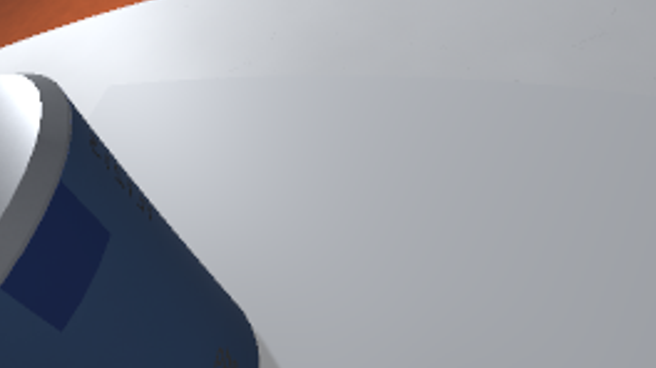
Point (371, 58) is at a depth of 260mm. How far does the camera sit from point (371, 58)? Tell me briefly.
The stated value is 260mm.

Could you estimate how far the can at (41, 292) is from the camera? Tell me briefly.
92mm.

